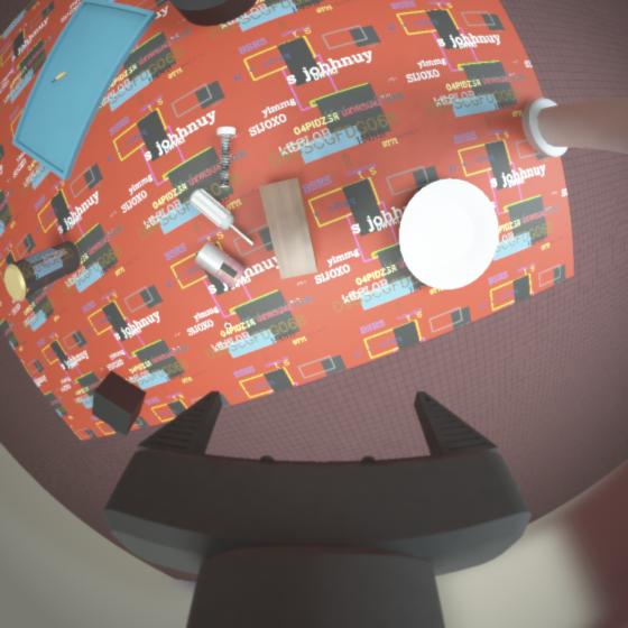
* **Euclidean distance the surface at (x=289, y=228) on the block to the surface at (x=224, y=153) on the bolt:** 12.7 centimeters
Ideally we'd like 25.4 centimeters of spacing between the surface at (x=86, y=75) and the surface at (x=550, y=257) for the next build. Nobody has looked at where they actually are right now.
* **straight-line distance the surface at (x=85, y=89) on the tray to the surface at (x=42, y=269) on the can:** 27.7 centimeters
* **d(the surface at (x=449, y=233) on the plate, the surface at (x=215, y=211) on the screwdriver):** 30.1 centimeters
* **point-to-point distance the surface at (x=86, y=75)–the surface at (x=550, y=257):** 78 centimeters
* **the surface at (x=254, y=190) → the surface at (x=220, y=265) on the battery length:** 10.2 centimeters
